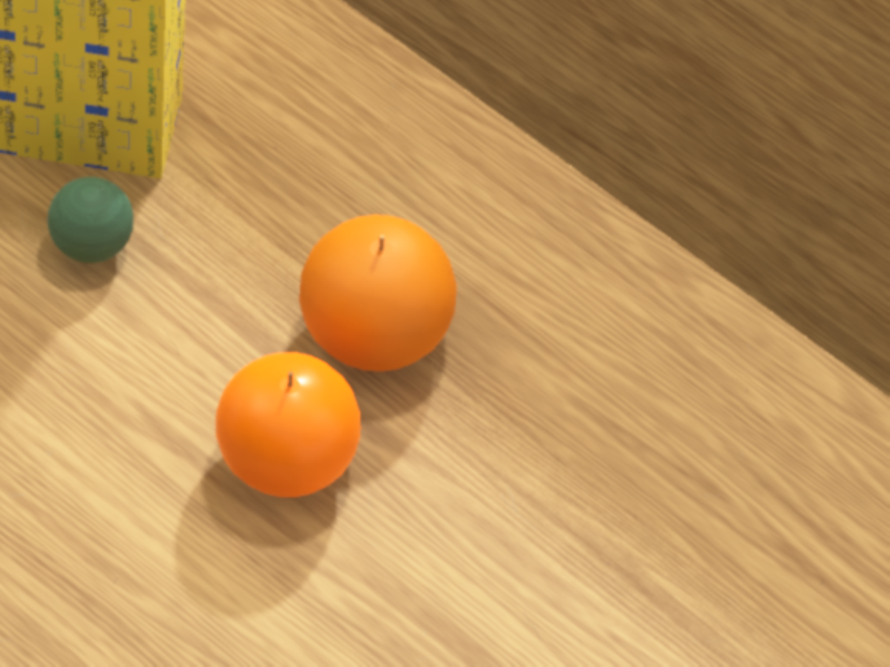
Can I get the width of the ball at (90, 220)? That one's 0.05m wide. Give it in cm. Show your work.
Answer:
True size = 5.0 cm, as given
So the width is 5.0 cm.
